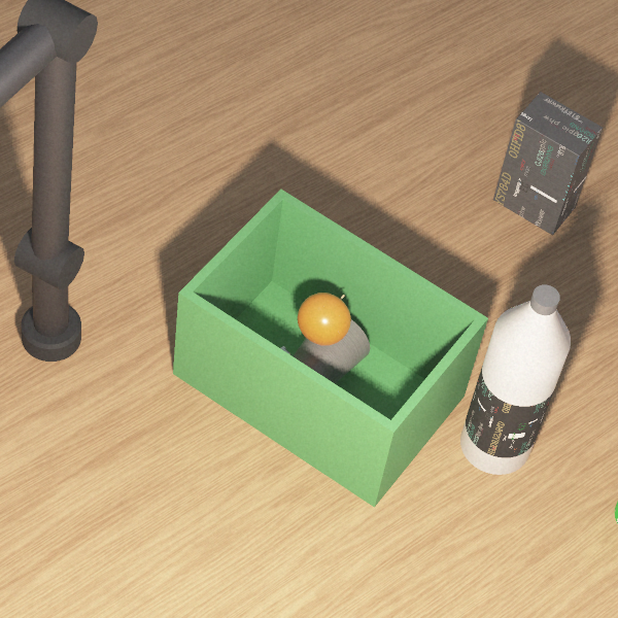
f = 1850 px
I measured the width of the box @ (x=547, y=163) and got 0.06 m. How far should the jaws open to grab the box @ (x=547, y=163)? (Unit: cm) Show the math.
True size = 6.0 cm (from the question)
So the width is 6.0 cm.
